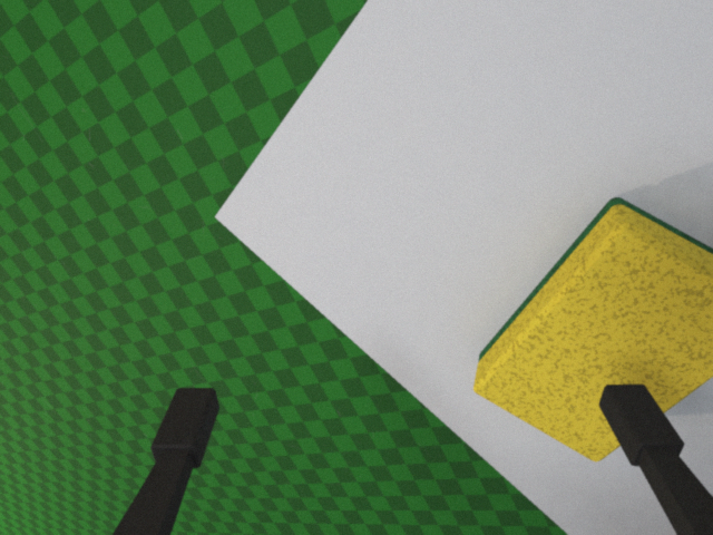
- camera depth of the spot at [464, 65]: 171 millimetres.
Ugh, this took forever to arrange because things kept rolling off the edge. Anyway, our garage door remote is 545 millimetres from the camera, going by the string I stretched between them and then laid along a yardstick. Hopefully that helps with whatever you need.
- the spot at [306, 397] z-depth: 283 millimetres.
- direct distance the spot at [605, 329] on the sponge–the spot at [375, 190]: 101 millimetres.
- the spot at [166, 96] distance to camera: 217 millimetres.
